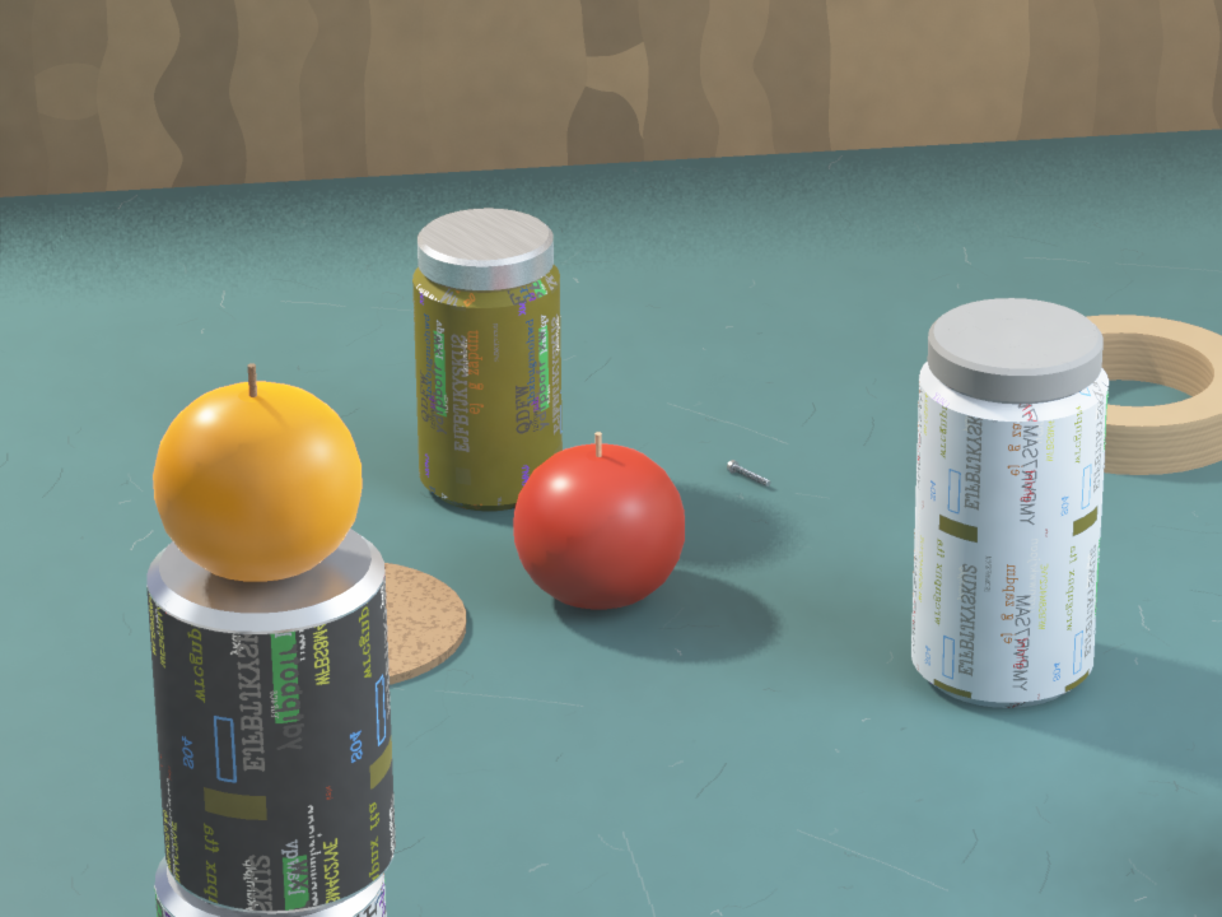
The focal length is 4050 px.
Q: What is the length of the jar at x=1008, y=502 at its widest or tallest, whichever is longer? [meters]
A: 0.16
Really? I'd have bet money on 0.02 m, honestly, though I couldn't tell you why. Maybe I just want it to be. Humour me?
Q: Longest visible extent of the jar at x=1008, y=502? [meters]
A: 0.16
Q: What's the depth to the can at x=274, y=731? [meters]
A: 1.24
